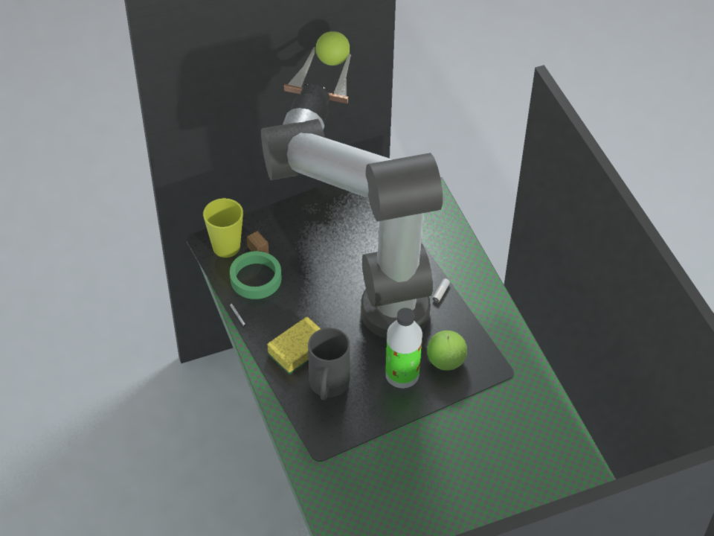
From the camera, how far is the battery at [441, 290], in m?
2.66 m
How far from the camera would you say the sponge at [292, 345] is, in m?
2.55 m
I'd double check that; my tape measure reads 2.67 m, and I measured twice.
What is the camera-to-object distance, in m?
2.67 m
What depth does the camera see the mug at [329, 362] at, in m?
2.55 m
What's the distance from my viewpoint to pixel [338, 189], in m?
2.97 m
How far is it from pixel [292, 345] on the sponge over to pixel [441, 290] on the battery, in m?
0.32 m
